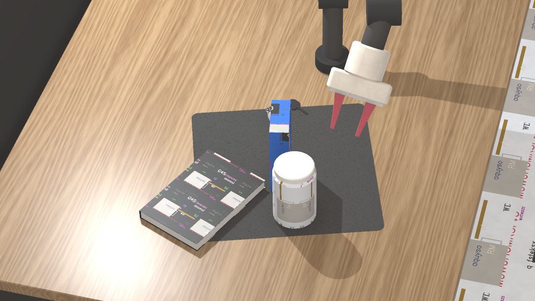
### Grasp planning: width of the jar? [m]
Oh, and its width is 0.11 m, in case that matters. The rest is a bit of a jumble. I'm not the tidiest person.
0.11 m.

